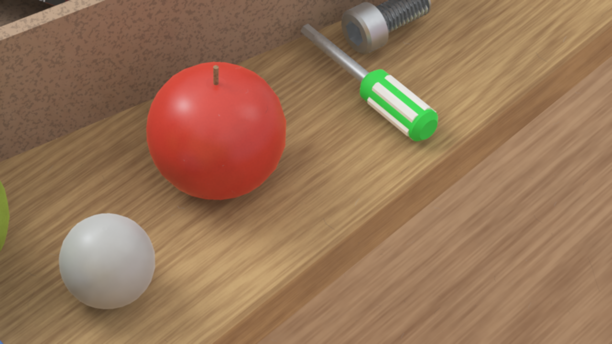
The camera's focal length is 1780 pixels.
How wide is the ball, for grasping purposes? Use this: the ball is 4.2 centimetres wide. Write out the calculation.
Physical span: about 4.2 cm (given)
Answer: 4.2 cm
